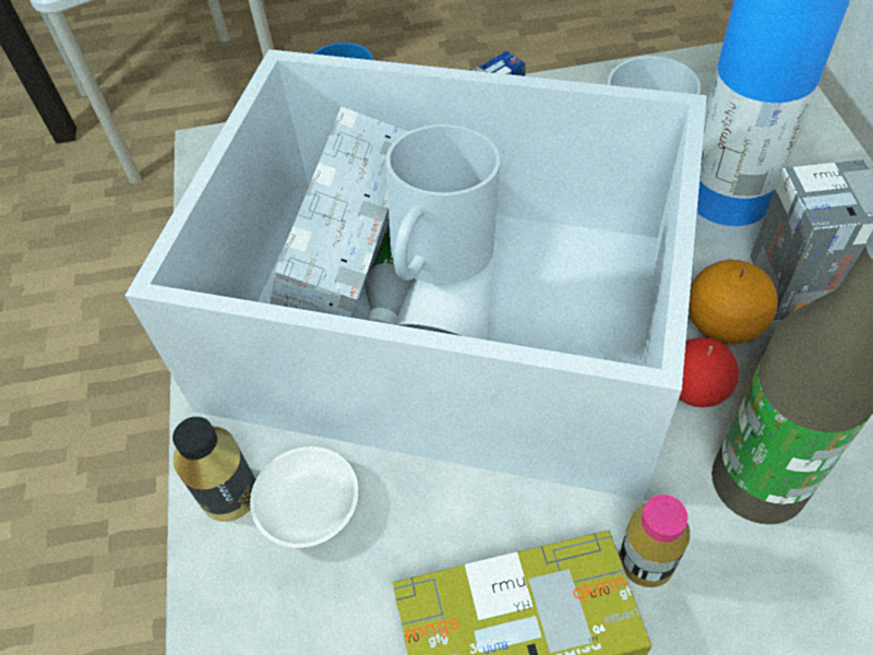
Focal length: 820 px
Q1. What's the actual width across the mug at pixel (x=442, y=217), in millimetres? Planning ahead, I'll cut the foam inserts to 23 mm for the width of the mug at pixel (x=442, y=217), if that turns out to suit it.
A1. The span of the mug at pixel (x=442, y=217) from edge to edge is 84 mm.

